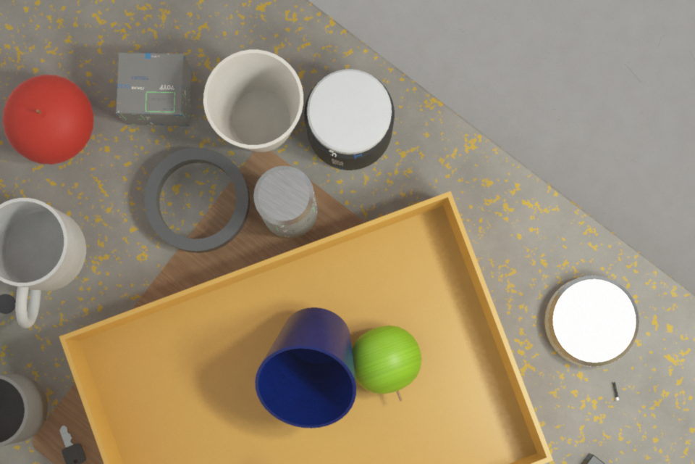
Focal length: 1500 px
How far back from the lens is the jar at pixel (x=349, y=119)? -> That's 1.35 metres.
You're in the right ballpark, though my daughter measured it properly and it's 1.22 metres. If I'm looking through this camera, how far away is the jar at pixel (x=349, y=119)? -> 1.22 metres, going by the figure you gave.
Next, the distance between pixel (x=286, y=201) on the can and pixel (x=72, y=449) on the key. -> It comes to 0.3 metres.
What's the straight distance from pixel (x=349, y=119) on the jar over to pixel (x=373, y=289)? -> 0.16 metres
